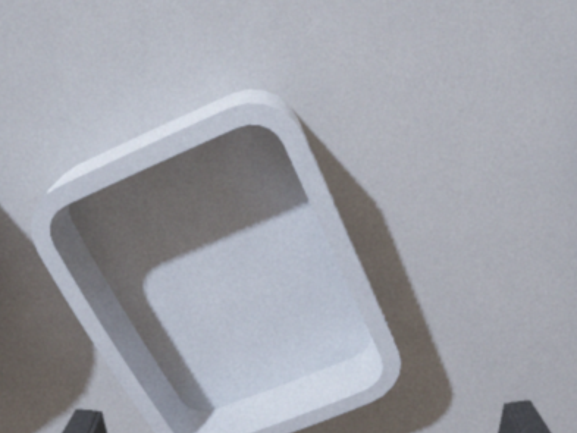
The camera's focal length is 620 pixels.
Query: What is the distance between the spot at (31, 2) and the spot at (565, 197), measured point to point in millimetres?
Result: 209 mm.
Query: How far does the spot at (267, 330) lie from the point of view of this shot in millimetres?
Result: 234 mm.
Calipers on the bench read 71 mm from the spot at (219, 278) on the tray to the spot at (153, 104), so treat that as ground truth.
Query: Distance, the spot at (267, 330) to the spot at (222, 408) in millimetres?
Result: 44 mm.
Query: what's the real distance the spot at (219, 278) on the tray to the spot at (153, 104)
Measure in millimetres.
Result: 71 mm.
